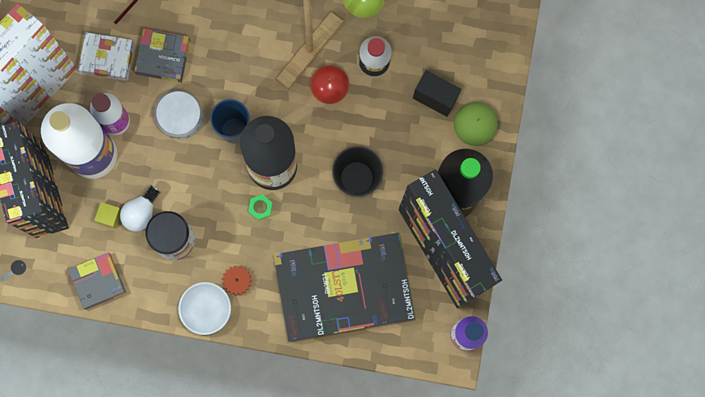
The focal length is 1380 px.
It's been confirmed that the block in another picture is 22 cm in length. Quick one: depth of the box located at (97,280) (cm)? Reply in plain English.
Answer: The box located at (97,280) sits 241 cm from the camera.
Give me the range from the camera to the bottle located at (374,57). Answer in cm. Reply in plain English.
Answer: In camera coordinates, the bottle located at (374,57) has a depth of 239 cm.
